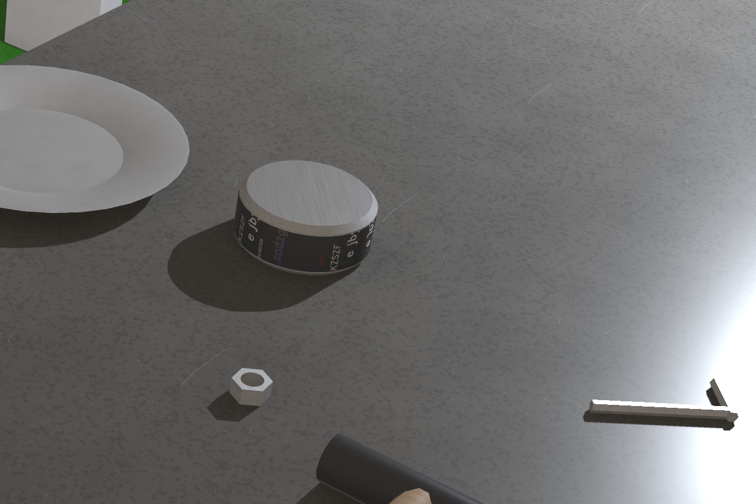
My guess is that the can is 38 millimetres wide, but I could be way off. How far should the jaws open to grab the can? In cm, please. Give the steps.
Depth ≈ 107.7 cm
Opposite edges: (236, 204), (373, 230)
Span in pixels = √((373 − 236)² + (230 − 204)²) = 139 px
Focal length ≈ 1800 px
True span = depth × span in pixels ÷ focal length = 107.7 × 139 ÷ 1800 = 8.3 cm
